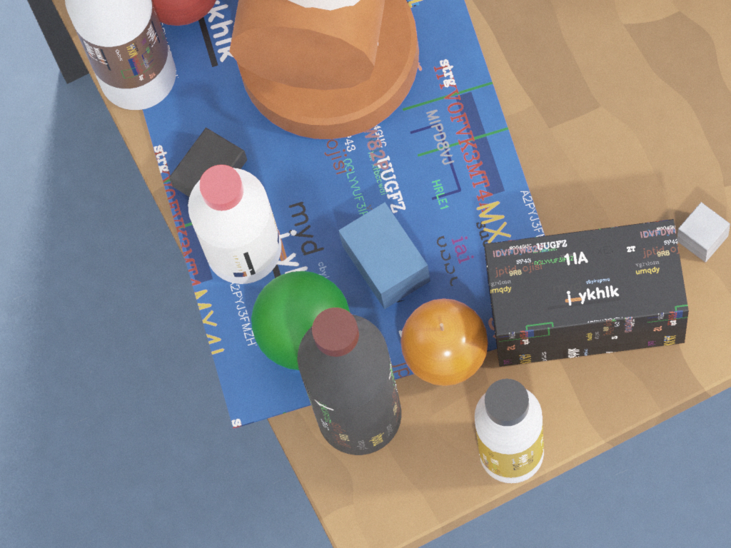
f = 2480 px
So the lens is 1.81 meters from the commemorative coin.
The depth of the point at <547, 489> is 2.5 meters.
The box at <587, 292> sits 1.76 meters from the camera.
